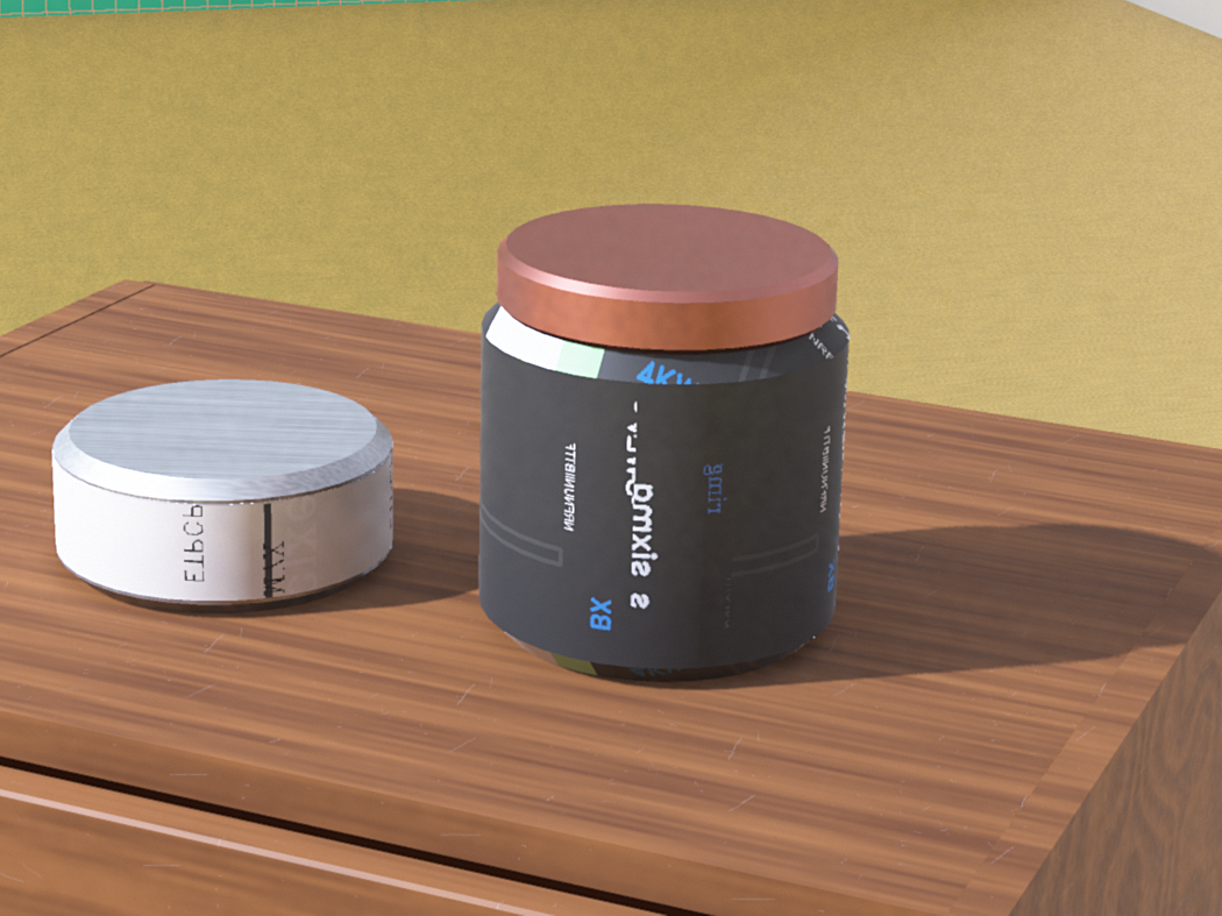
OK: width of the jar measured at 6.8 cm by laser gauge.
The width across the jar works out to 6.8 cm.
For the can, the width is 6.6 cm.
